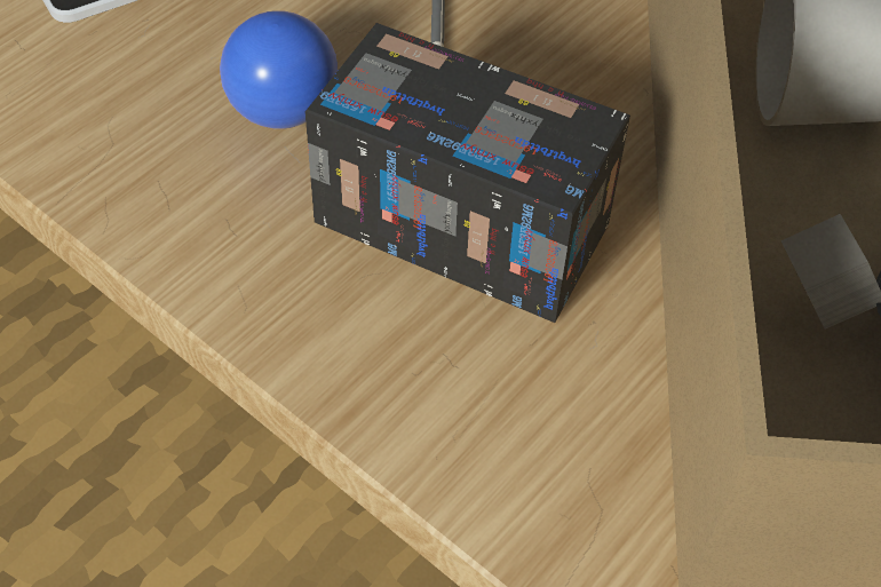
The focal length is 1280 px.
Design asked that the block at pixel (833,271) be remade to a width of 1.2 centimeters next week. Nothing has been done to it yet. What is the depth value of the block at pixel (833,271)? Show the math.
Actual size ~ 2.7 cm
Edge pixels: (803, 286), (864, 256)
Size in the image = sqrt((864 - 803)**2 + (286 - 256)**2) = 68 px
Depth = focal length * actual size / size in the image = 1280 * 2.7 / 68 = 50.8 cm
